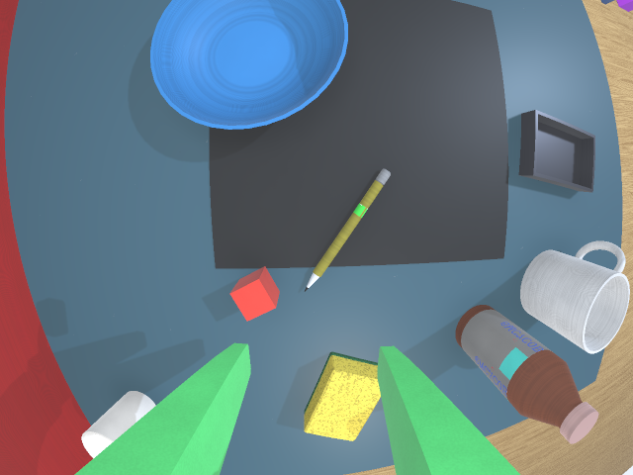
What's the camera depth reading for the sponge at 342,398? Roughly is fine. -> approx. 11 inches
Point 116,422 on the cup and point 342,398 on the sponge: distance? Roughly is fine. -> approx. 10 inches
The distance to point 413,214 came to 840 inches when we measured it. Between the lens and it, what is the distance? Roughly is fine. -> That 840 inches doesn't fit this picture. I'd estimate 11 inches.
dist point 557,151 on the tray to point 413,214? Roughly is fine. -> approx. 8 inches
